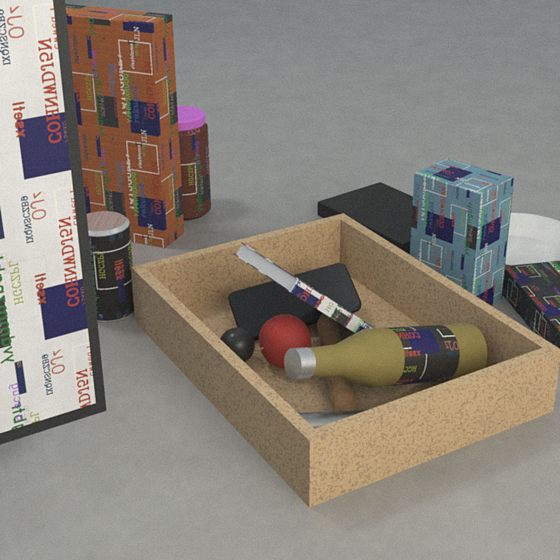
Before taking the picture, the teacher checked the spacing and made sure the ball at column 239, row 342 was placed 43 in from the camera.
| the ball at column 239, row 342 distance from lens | 43 in |
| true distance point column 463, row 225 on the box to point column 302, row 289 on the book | 10 in |
